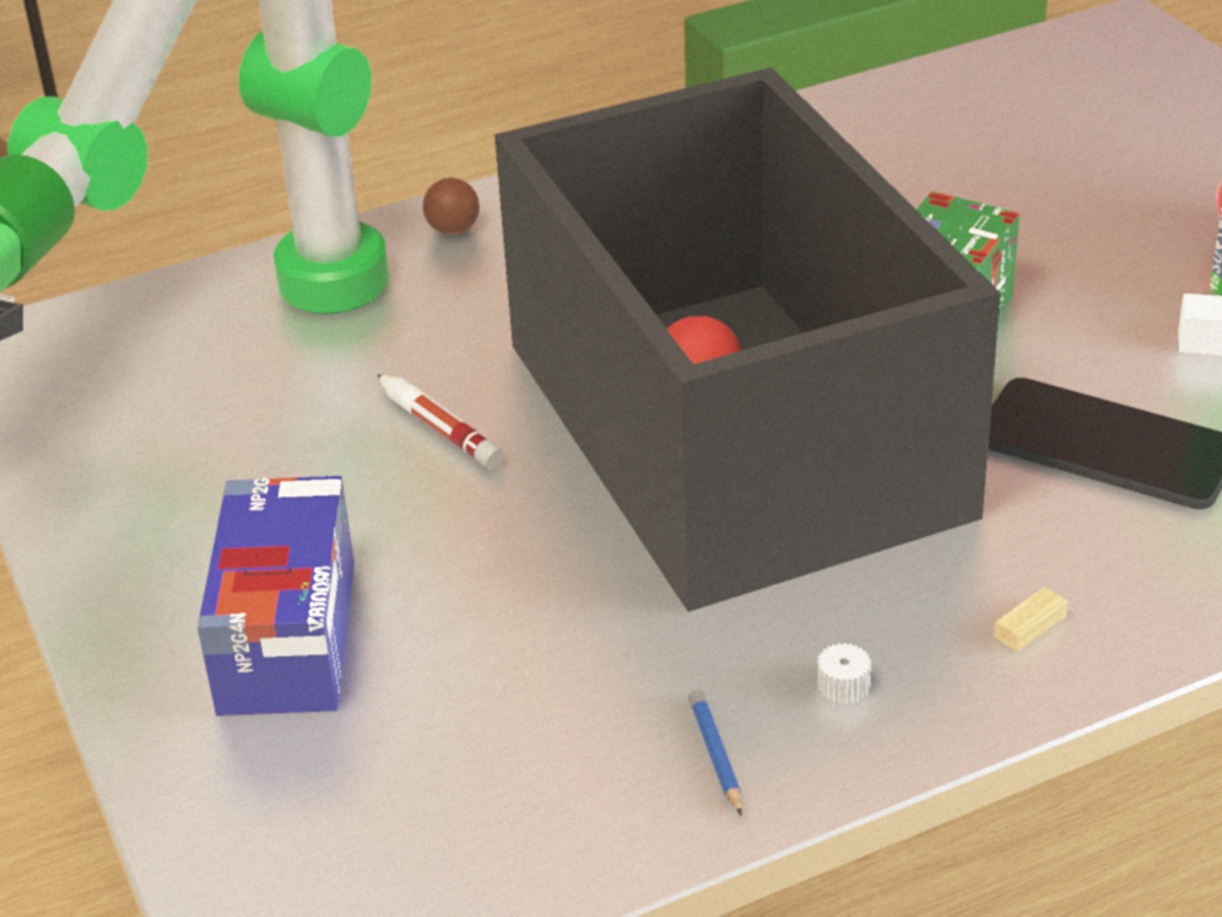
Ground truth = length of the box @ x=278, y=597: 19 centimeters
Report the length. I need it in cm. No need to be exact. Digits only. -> 19
